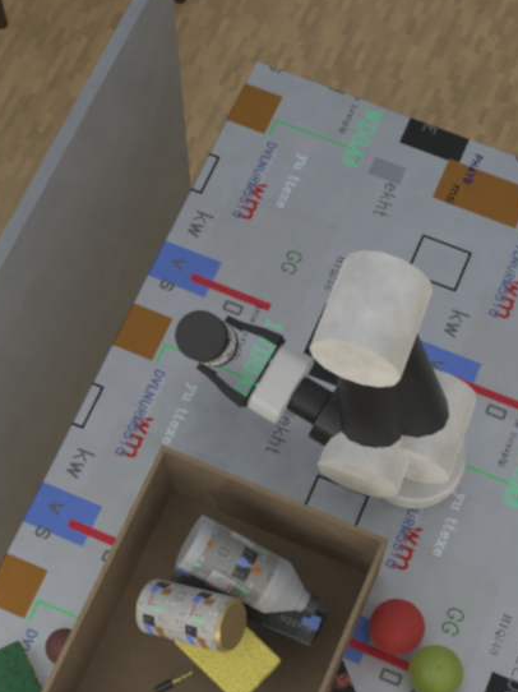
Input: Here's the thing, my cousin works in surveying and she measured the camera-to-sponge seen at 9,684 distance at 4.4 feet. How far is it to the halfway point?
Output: 2.2 feet
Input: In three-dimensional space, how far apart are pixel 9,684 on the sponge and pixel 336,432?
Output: 1.2 feet
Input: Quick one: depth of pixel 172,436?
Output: 4.8 feet
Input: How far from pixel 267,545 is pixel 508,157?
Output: 1.7 feet
